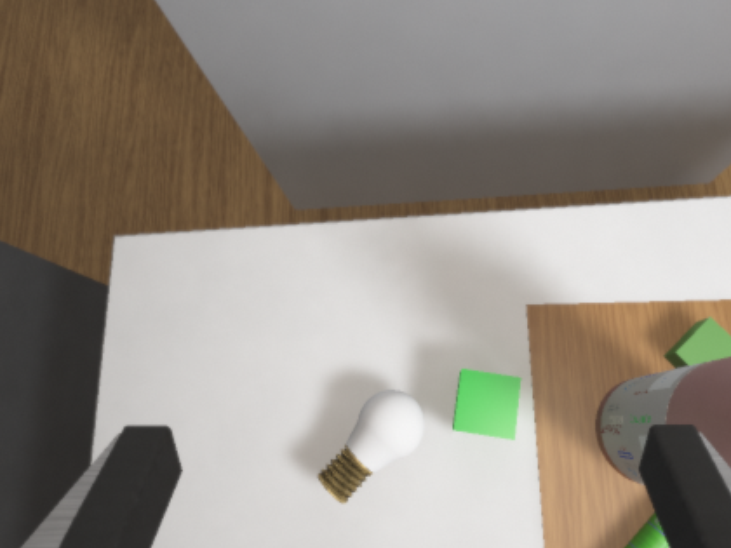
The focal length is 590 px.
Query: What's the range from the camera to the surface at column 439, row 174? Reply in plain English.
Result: About 100.7cm from the camera.
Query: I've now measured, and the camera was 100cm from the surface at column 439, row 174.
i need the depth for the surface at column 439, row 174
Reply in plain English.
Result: The depth is 100cm.
